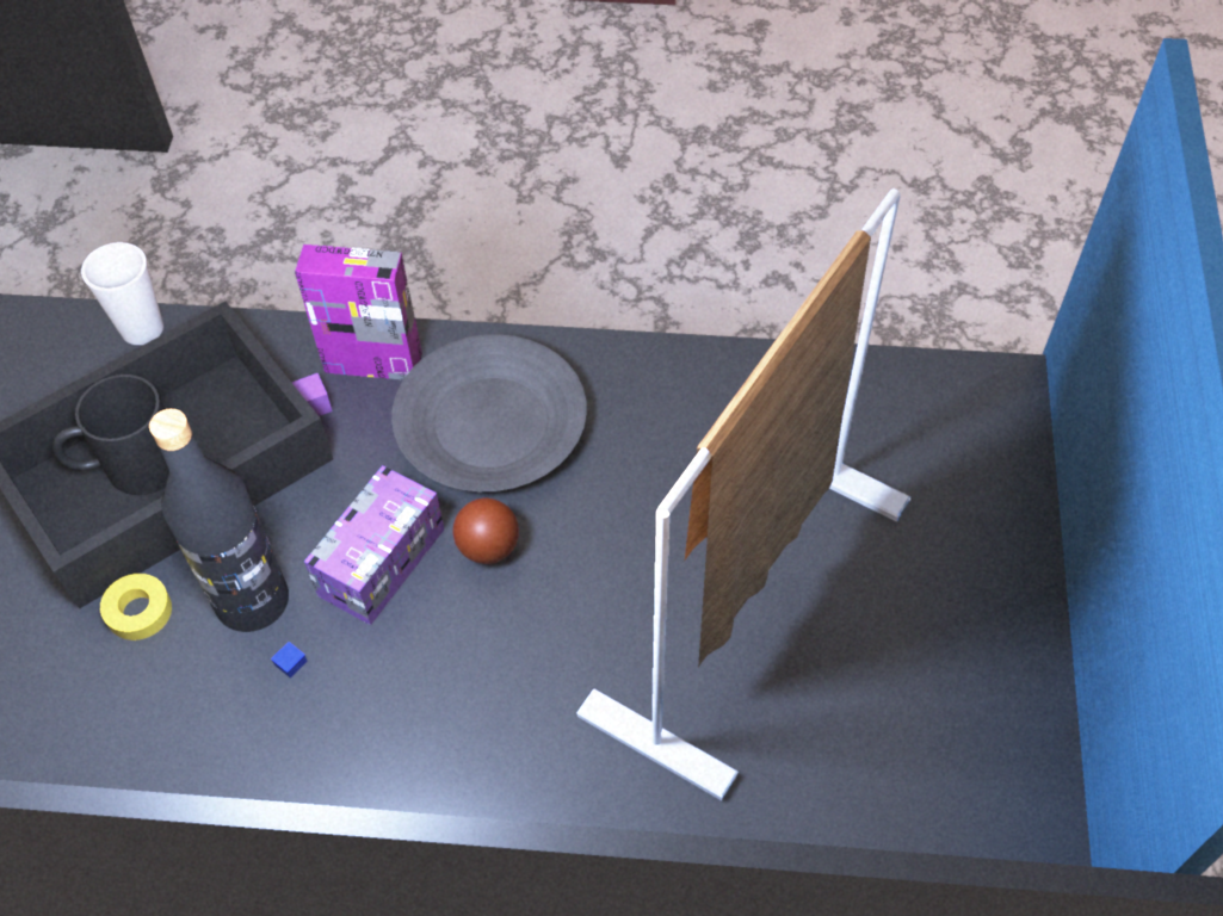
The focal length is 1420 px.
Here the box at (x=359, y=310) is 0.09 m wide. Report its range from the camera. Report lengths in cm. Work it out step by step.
Real size = 9.0 cm (from the question)
Edge pixels: (309, 320), (411, 300)
Apparent size = √((411 − 309)² + (320 − 300)²) = 104 px
Depth = focal length × real size ÷ apparent size = 1420 × 9.0 ÷ 104 = 122.9 cm
